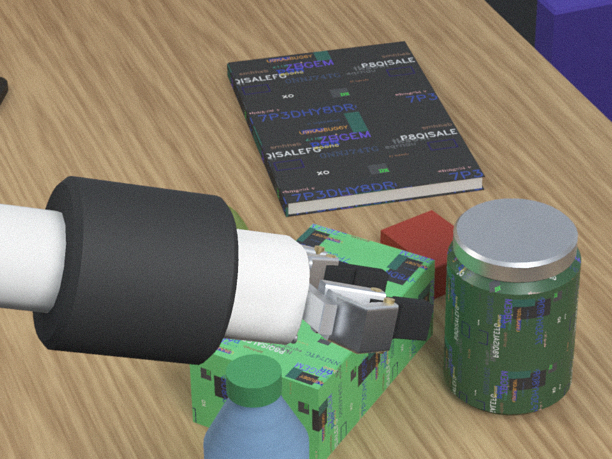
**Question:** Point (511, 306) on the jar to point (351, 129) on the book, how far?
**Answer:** About 37.3 centimeters.

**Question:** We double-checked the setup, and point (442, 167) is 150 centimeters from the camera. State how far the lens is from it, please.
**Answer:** 150 centimeters.

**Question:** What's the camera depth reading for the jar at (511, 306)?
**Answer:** About 120.9 centimeters.

